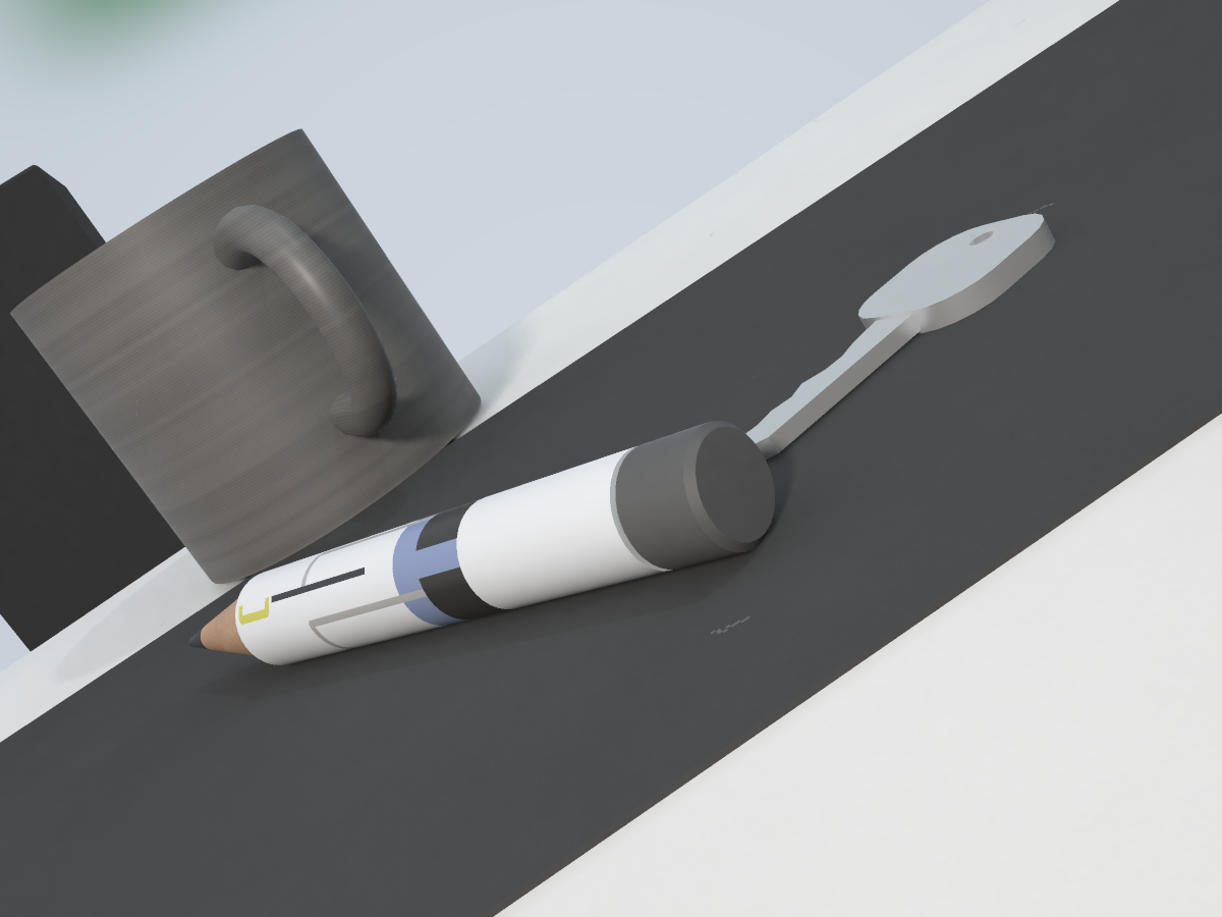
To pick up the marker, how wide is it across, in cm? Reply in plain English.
About 1.5 cm.
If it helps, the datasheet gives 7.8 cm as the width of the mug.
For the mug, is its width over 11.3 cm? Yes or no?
no
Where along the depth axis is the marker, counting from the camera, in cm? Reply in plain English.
18.4 cm from the camera.
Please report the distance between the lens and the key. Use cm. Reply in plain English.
Depth: 20.3 cm.
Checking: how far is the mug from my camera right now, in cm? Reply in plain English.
30.9 cm from the camera.
